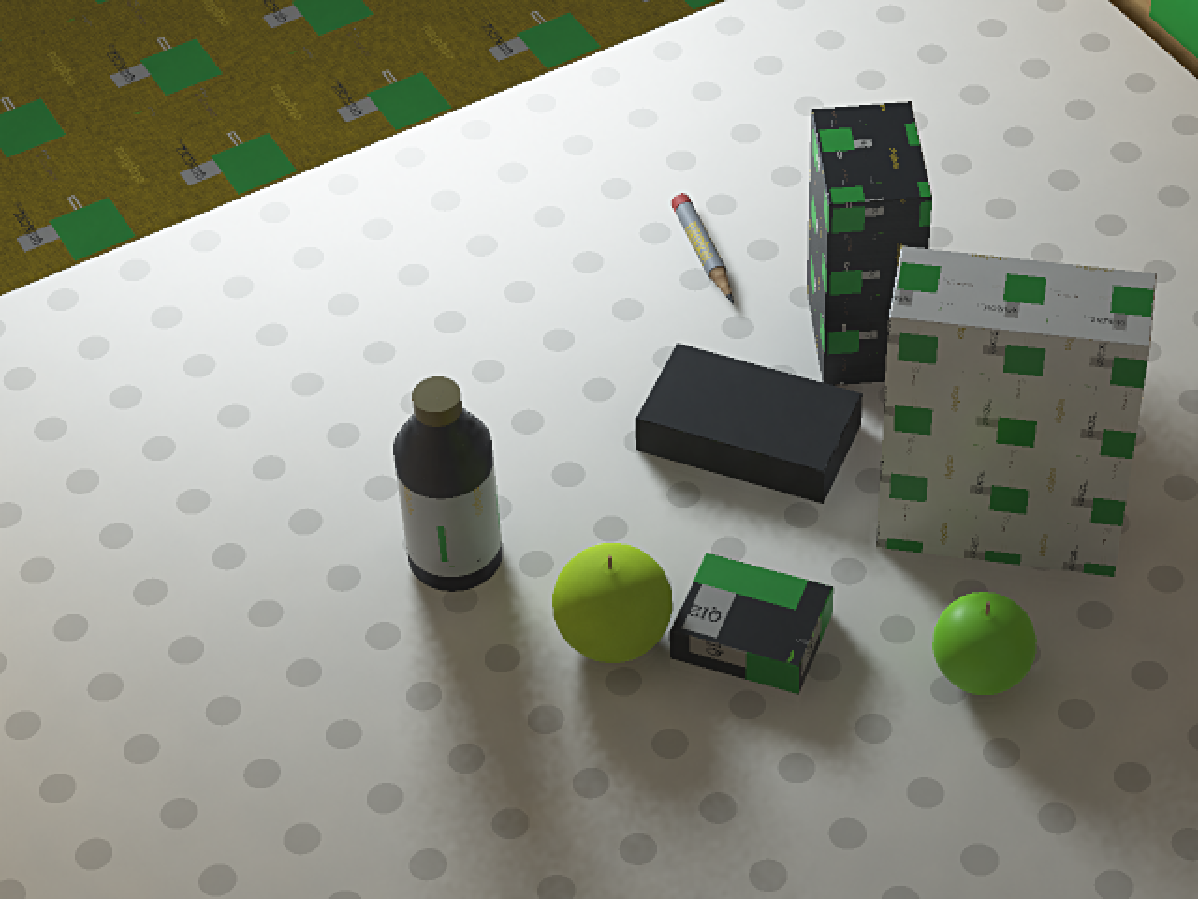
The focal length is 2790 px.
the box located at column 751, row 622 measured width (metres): 0.09
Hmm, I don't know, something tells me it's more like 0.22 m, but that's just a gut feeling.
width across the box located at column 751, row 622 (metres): 0.09
